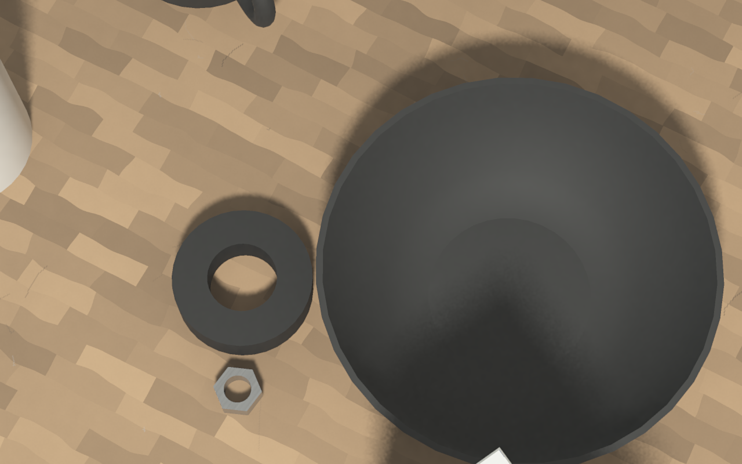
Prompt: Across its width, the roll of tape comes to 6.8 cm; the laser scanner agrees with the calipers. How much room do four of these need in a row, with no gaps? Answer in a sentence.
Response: That would be 27.2 cm.

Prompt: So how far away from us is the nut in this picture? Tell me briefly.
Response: 79.9 cm from the camera.

